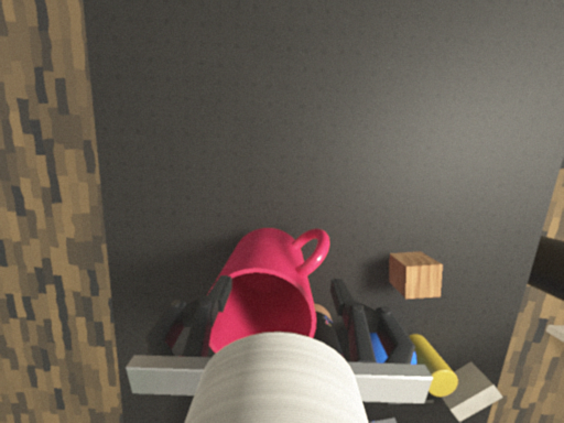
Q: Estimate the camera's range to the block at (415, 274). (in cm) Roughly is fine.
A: 24 cm
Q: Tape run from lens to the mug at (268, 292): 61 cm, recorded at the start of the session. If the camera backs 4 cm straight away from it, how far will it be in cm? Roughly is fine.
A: 65 cm
